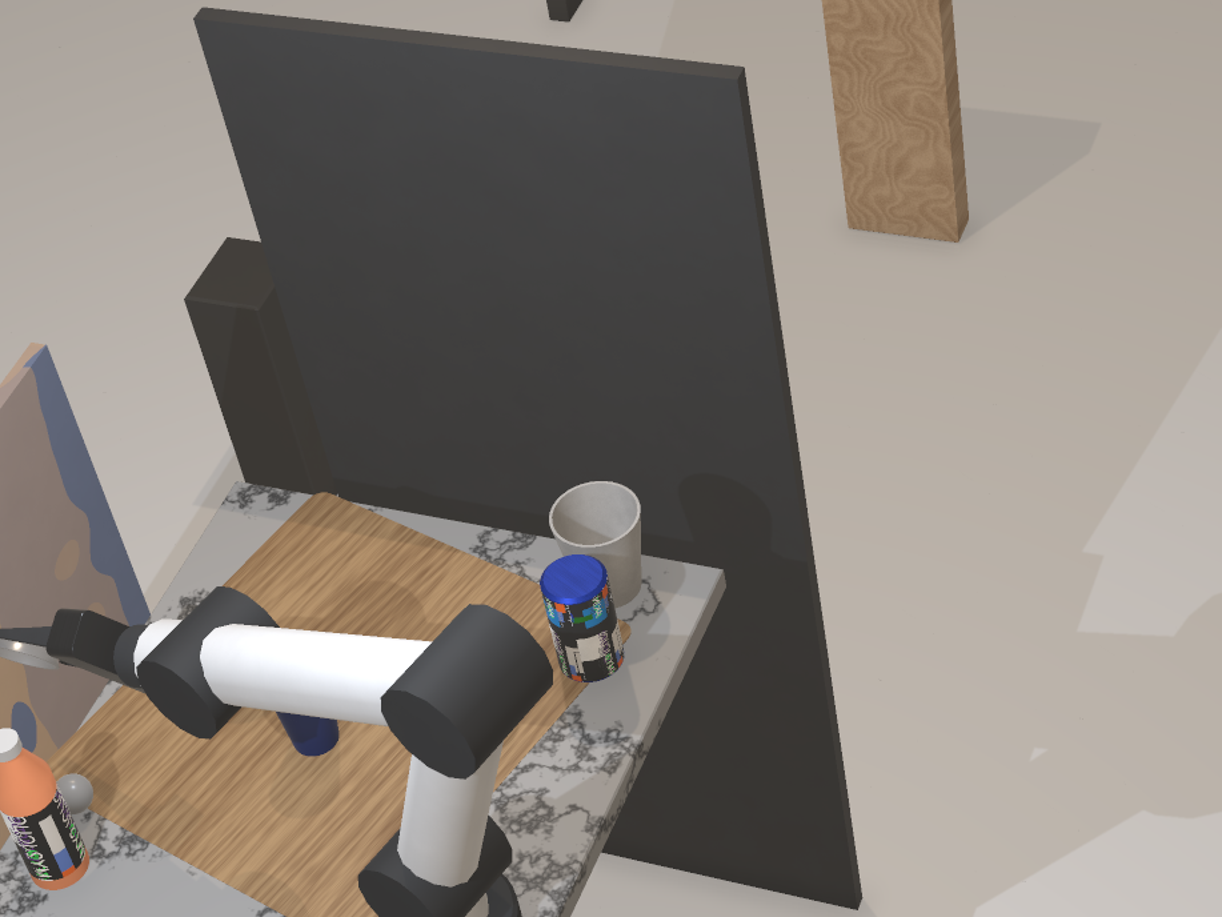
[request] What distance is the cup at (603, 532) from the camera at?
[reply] The camera is 290 cm from the cup at (603, 532).
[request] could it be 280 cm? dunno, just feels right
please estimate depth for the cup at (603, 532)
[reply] The cup at (603, 532) sits about 290 cm away.
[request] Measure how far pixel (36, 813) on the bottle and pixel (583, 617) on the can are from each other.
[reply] Straight line: 55 cm.
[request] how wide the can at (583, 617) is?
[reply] I'd put it at 6 cm.
